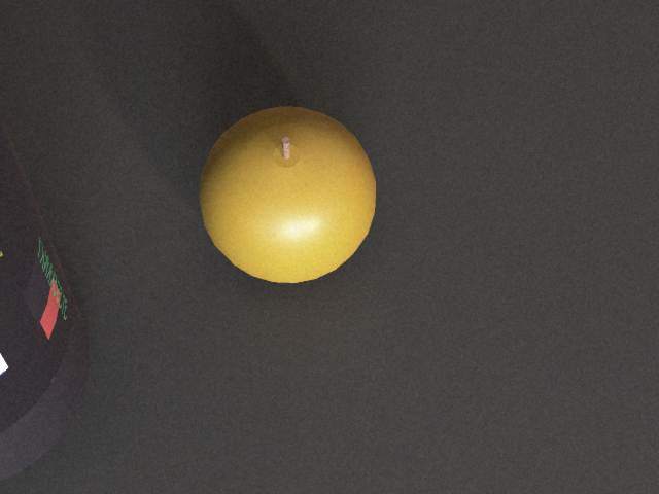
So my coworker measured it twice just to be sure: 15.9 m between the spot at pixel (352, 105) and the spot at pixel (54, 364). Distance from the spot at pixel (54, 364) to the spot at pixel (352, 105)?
Roughly 15.9 cm. The 15.9 m figure must have the wrong number or unit.
